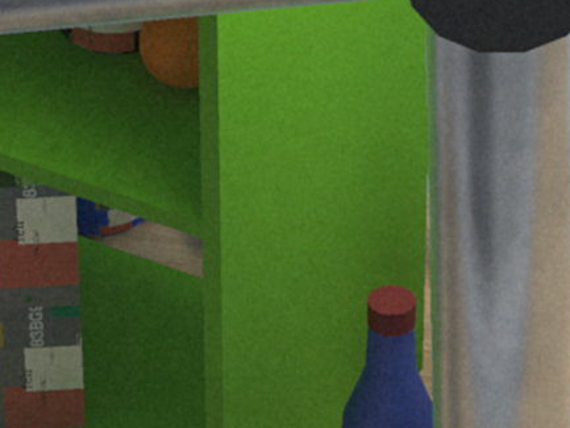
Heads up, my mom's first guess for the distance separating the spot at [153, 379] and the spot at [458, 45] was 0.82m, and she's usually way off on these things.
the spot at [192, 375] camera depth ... 2.75m
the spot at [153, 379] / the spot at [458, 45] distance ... 0.64m
